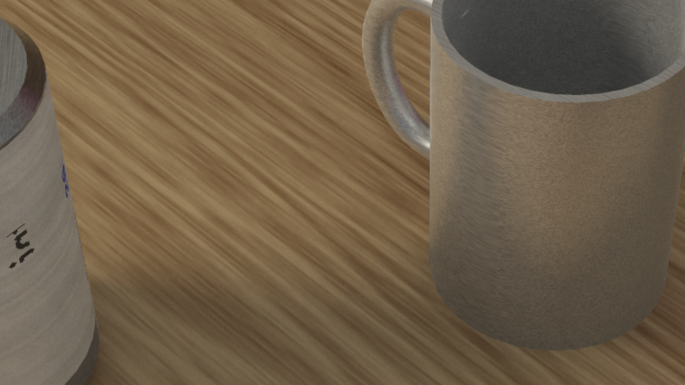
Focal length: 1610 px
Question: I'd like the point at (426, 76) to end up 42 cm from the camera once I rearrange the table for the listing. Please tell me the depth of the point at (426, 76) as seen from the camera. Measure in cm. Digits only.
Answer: 57.6

